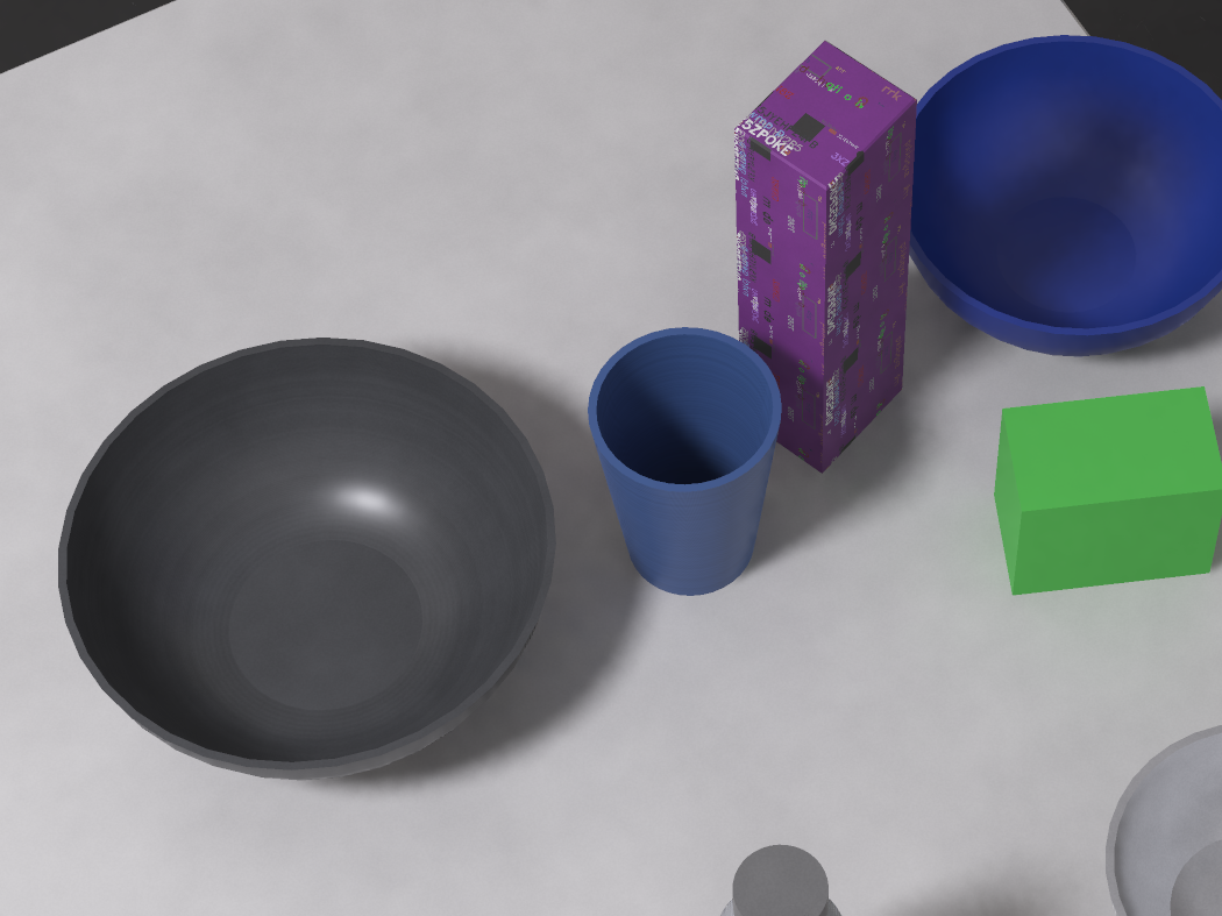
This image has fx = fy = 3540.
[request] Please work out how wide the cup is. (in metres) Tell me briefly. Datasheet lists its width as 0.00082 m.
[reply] It looks closer to 0.06 m, so I'd double-check that 0.00082 m.
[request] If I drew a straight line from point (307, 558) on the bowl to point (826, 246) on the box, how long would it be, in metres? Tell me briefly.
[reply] The distance is about 0.24 m.
